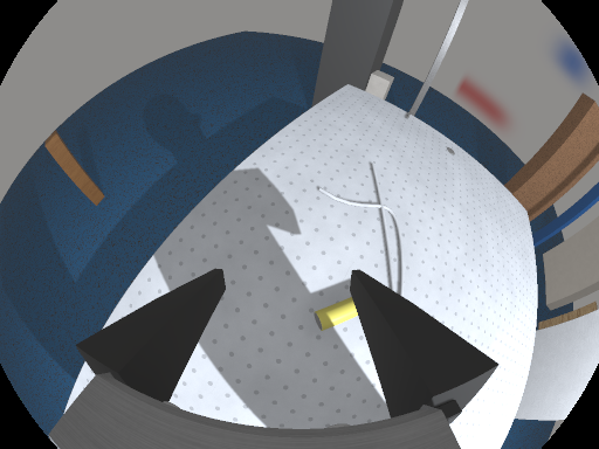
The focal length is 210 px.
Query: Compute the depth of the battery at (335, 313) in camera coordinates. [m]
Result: Roughly 0.155 meters.
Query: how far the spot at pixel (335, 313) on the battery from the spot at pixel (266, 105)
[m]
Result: Roughly 1.765 meters.
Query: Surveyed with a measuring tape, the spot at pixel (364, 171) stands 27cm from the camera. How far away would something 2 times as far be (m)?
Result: 0.54 meters.
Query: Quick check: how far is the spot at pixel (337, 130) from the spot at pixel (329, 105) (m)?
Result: Roughly 0.086 meters.
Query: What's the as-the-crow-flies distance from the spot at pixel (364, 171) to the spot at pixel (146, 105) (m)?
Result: Roughly 2.456 meters.
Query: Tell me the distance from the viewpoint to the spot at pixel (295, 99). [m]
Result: Roughly 1.661 meters.
